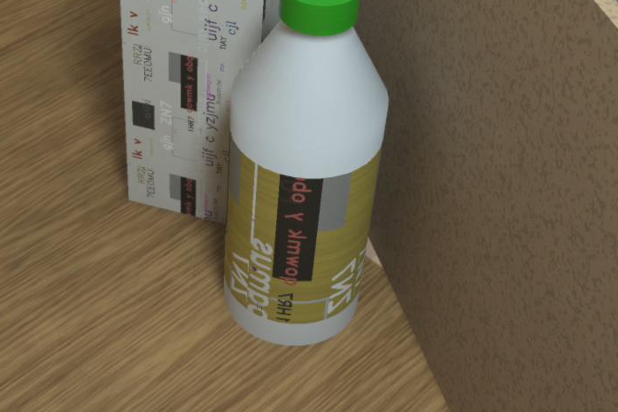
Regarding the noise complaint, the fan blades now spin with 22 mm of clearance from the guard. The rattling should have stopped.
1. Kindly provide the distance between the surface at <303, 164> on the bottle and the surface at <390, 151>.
Somewhere around 86 mm.
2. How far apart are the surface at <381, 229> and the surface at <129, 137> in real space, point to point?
It comes to 128 mm.
